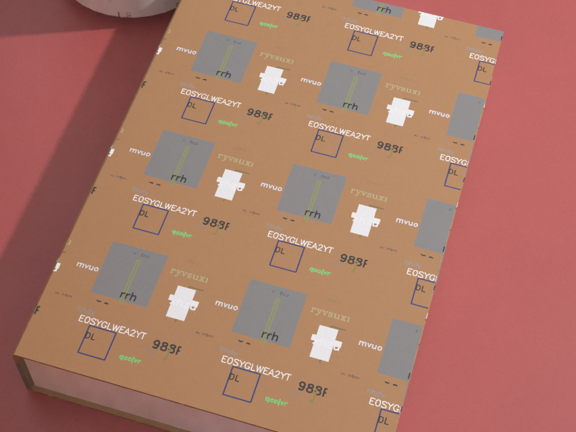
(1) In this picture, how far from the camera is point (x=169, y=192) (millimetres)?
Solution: Approximately 436 mm.
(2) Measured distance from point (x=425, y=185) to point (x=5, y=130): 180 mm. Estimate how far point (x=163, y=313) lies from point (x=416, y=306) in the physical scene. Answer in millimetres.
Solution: Approximately 91 mm.
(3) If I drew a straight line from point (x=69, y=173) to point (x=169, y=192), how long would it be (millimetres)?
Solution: Approximately 62 mm.
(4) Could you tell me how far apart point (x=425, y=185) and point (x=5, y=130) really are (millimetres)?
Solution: 180 mm.
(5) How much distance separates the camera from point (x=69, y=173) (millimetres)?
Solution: Approximately 487 mm.
